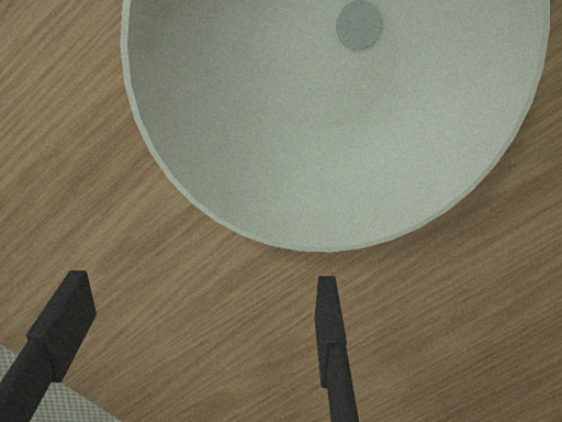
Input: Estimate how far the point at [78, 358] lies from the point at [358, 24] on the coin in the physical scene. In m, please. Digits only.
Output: 0.308
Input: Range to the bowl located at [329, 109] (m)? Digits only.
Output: 0.25
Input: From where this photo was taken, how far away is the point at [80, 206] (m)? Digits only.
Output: 0.277
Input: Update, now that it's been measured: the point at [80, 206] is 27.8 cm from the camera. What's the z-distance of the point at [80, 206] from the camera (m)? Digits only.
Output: 0.278
